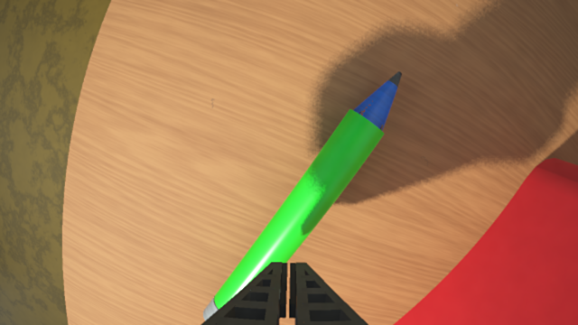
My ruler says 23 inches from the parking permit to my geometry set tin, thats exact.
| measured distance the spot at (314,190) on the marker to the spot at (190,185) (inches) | 2.2 |
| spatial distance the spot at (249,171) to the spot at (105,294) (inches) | 5 |
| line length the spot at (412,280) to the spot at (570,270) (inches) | 3.4 |
